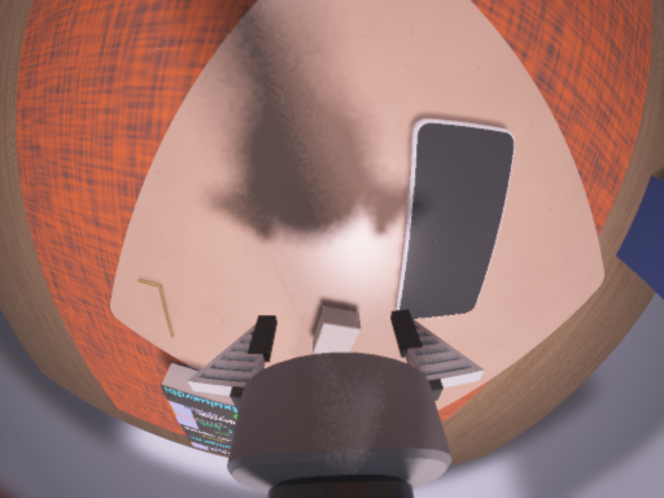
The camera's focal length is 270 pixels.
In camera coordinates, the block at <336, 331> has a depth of 20 centimetres.
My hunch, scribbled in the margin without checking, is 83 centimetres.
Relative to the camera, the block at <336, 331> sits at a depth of 20 centimetres.
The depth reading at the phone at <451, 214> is 16 centimetres.
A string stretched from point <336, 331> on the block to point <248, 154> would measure 14 centimetres.
